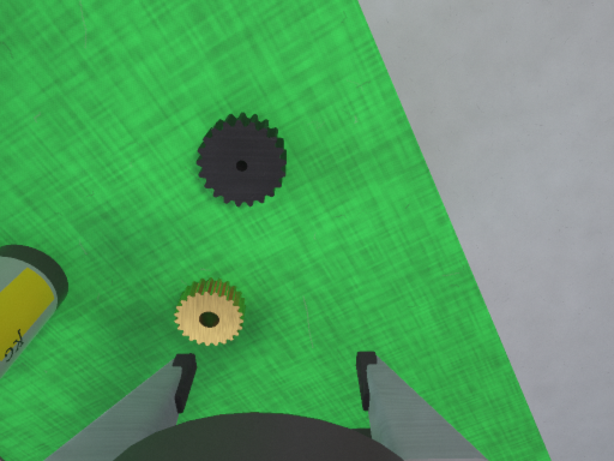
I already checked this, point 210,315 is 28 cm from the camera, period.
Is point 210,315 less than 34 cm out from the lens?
Yes
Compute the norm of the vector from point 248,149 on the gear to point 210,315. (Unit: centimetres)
Straight line: 13 cm.
